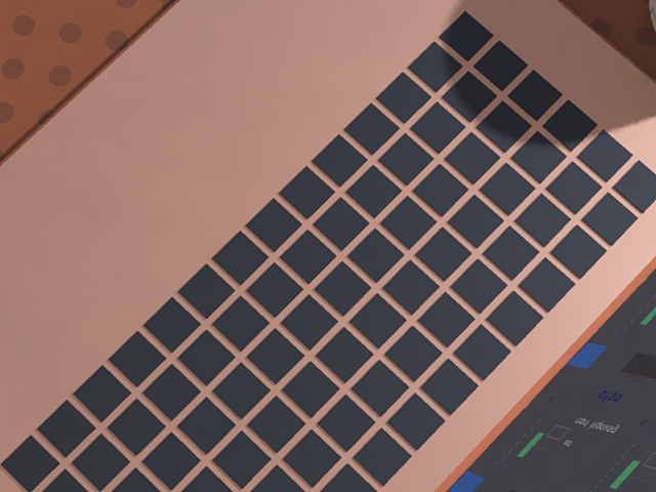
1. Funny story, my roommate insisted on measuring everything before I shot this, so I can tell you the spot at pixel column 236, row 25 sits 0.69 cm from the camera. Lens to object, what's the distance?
It looks closer to 0.695 m, so I'd double-check that 0.69 cm.
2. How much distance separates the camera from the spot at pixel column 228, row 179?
0.675 m.
